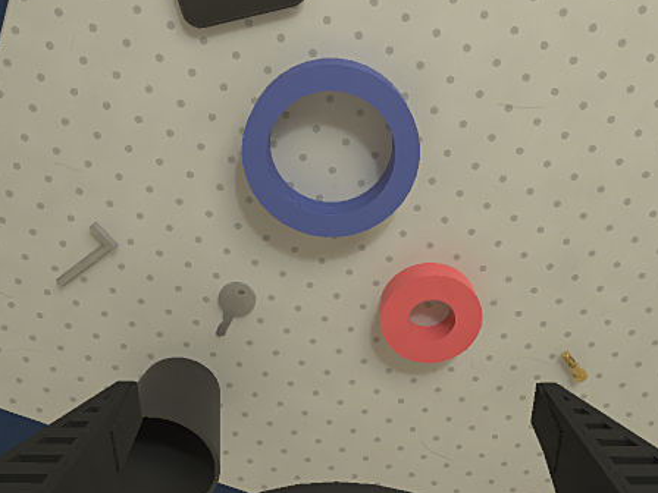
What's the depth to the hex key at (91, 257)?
17.2 in
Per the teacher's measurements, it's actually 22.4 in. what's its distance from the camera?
22.4 in
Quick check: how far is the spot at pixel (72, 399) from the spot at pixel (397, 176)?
15.2 in
